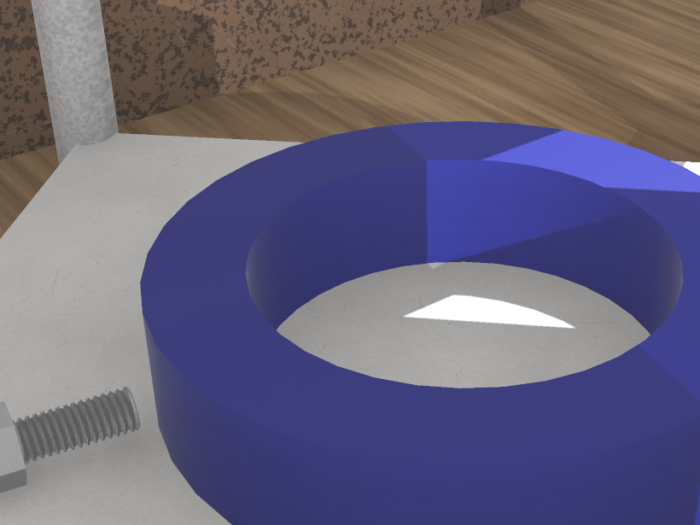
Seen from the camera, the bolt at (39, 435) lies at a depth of 8.5 inches.
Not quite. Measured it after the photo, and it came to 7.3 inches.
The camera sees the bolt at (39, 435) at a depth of 7.3 inches.
